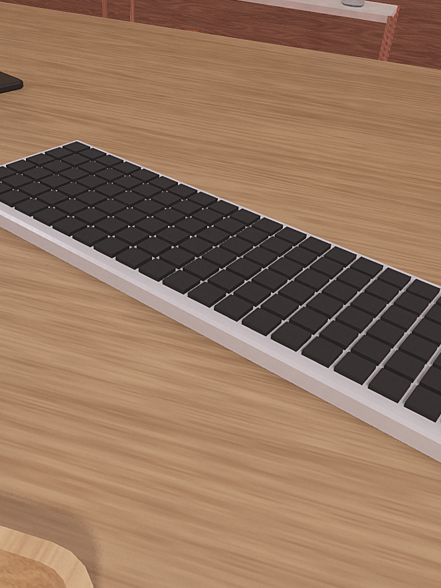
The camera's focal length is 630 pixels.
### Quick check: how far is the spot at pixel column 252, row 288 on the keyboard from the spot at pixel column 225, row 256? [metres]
about 0.037 metres

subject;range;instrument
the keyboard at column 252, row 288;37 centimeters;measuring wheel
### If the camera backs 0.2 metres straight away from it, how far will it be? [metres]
0.57 metres

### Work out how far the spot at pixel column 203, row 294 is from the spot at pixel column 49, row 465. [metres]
about 0.131 metres

